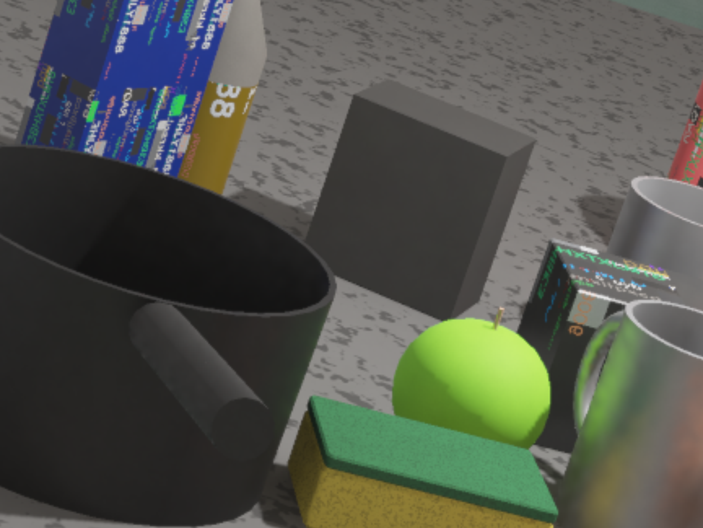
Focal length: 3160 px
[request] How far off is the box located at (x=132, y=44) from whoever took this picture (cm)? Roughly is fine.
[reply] 148 cm
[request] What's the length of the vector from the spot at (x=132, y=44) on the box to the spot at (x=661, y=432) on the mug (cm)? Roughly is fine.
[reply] 32 cm
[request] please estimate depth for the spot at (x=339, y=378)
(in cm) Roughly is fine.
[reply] 149 cm
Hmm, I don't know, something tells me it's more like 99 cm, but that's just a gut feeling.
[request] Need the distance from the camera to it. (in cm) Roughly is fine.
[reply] 149 cm
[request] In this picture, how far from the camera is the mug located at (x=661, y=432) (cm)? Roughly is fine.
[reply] 137 cm
